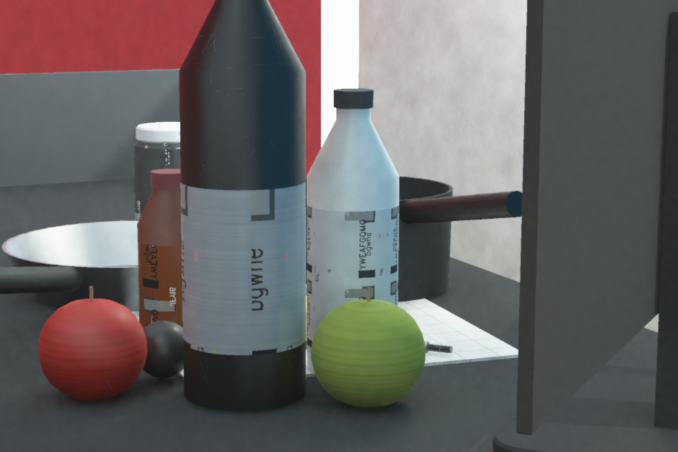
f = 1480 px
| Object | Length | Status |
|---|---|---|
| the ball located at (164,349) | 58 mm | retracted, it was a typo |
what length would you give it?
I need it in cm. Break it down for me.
Depth ≈ 109.6 cm
Opposite edges: (163, 320), (163, 377)
Apparent size = 377 - 320 = 57 px
Physical size = depth · apparent size / focal length = 109.6 · 57 / 1480 = 4.2 cm
